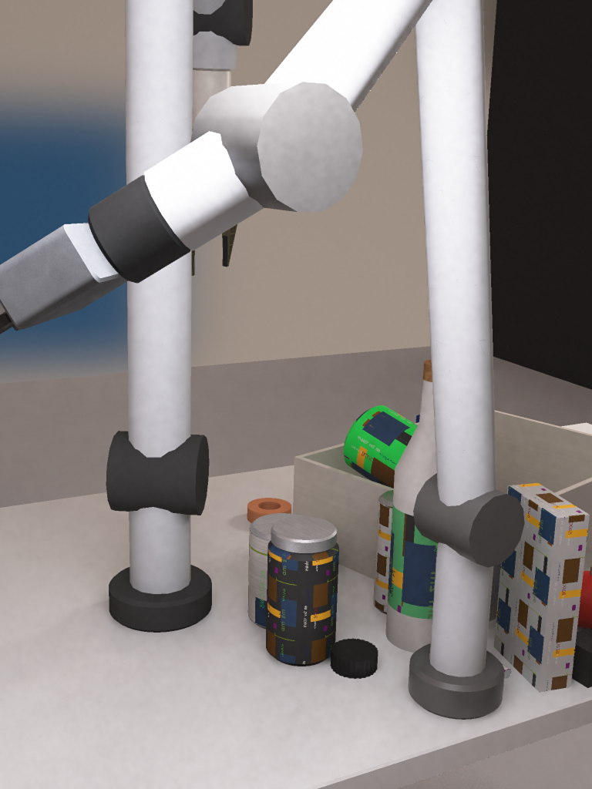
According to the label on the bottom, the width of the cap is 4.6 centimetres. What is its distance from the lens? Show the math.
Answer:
Actual size = 4.6 cm (given)
Edge pixels: (331, 658), (377, 658)
Apparent size = 377 − 331 = 46 px
Focal length ≈ 960 px
Depth = focal length × actual size / apparent size = 960 × 4.6 / 46 = 96.0 cm
